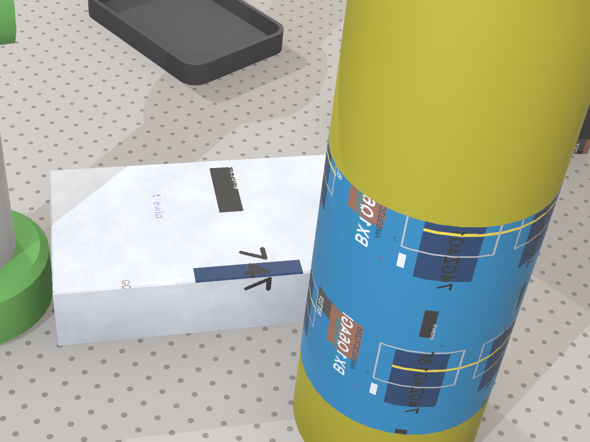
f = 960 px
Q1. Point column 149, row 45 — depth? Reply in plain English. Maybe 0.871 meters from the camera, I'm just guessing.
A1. The depth at point column 149, row 45 is 0.669 meters.

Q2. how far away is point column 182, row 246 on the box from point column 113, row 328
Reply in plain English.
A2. A string stretched from point column 182, row 246 on the box to point column 113, row 328 would measure 0.052 meters.

